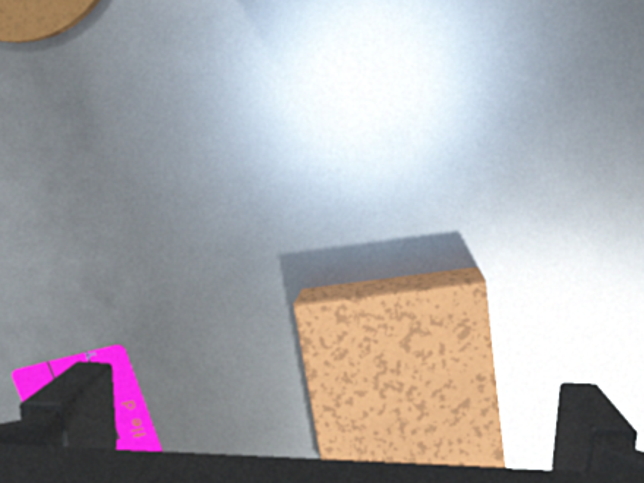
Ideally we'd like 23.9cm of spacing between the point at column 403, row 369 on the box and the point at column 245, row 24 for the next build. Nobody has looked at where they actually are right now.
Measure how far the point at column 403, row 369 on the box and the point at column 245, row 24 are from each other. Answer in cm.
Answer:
Straight line: 14.4cm.
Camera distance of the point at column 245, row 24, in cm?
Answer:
The point at column 245, row 24 sits about 21.8cm away.
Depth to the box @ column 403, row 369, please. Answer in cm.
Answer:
It's about 21.5cm away.
